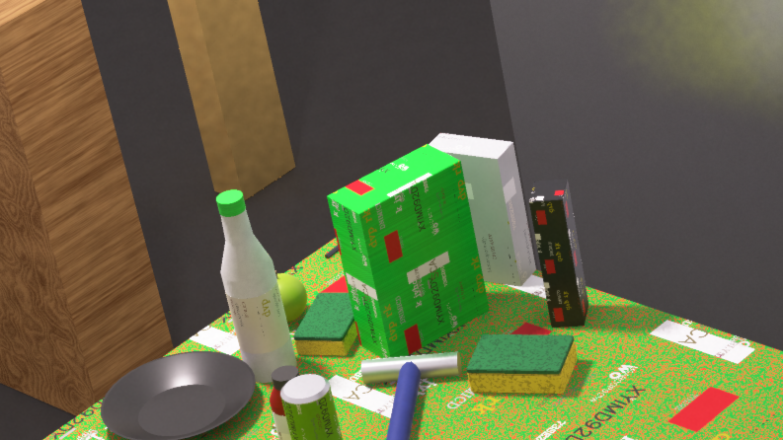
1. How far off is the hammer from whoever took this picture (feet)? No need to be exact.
Approximately 10 ft.
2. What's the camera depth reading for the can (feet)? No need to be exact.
Approximately 10 ft.
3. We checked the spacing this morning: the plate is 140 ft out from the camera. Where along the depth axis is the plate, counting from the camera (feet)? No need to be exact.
That 140 ft doesn't fit this picture. I'd estimate 11 ft.
